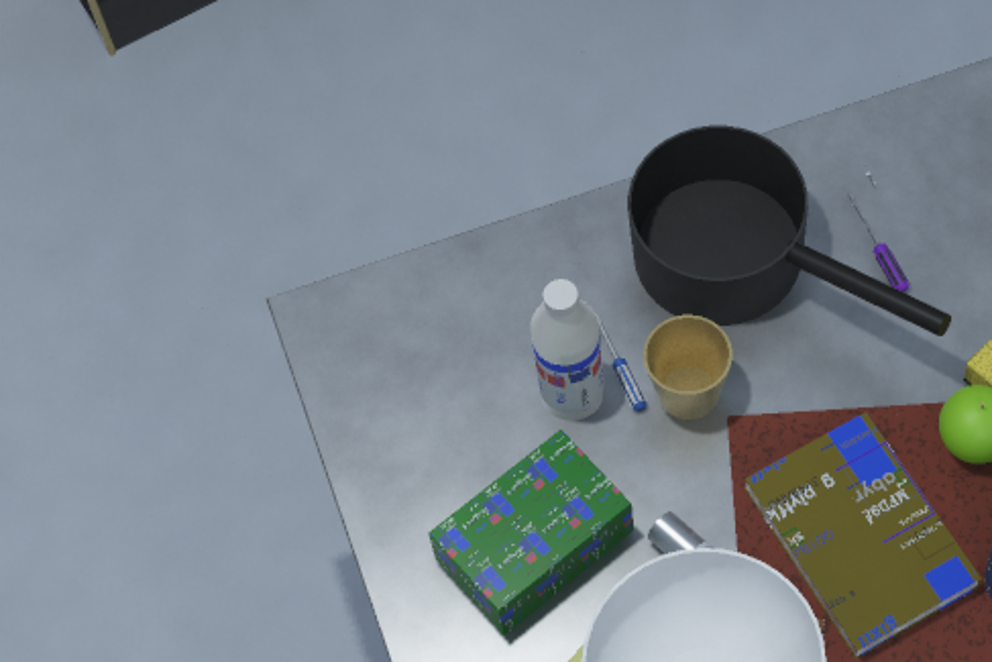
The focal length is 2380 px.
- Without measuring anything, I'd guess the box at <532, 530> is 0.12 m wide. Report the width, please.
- 0.11 m.
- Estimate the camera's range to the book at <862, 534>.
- 2.16 m.
